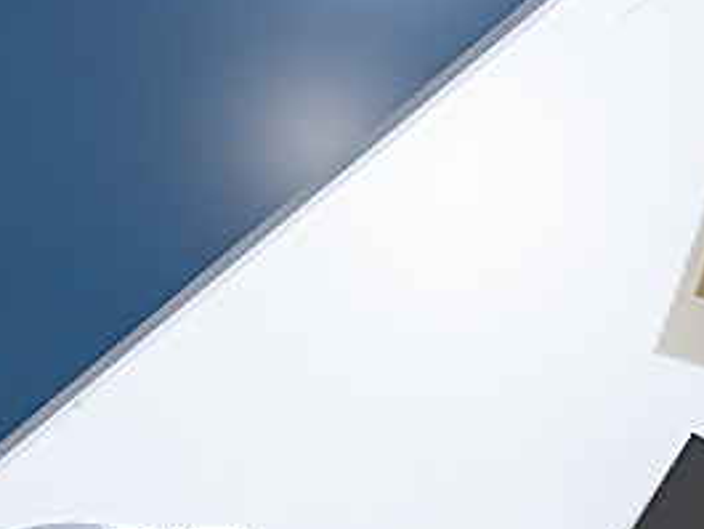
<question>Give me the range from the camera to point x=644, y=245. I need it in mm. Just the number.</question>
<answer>267</answer>
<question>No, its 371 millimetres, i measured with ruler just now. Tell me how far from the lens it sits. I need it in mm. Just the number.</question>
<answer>371</answer>
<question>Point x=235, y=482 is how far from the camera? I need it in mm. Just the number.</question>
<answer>364</answer>
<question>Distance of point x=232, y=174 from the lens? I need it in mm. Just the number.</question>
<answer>1223</answer>
